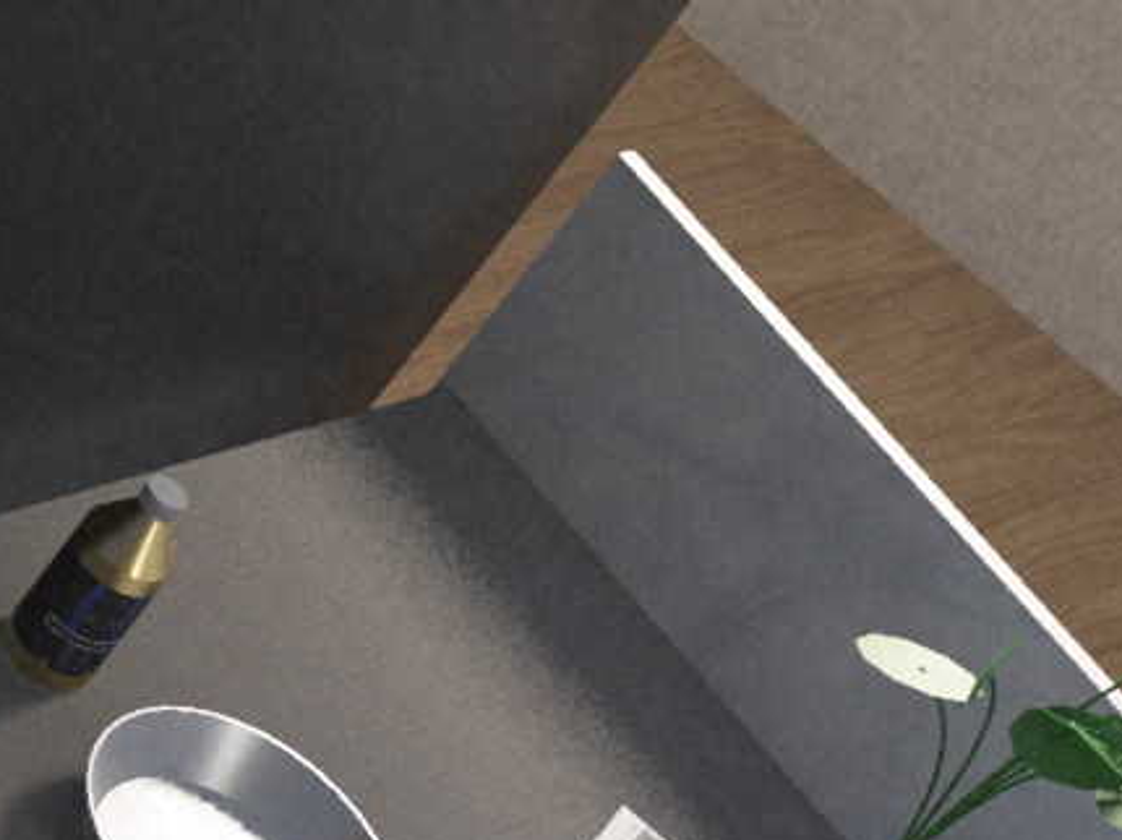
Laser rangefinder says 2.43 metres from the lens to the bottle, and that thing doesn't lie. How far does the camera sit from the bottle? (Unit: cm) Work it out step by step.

Depth = 243.0 cm, as given
Answer: 243.0 cm
